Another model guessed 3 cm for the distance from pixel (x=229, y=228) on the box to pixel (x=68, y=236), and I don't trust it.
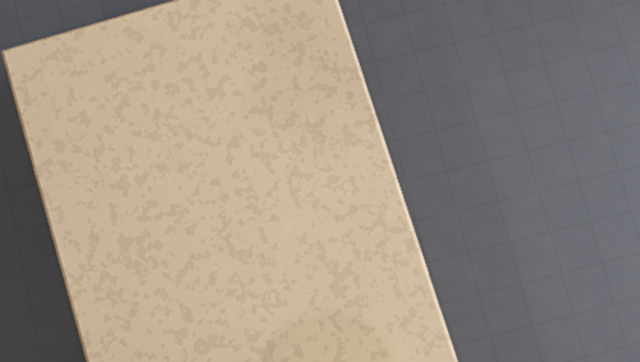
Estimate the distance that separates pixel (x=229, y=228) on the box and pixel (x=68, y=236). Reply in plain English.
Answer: Around 3.6 cm.
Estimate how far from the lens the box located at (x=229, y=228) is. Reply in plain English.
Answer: 18.3 cm, roughly.
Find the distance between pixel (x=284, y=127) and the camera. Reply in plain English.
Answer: 18.7 cm, roughly.
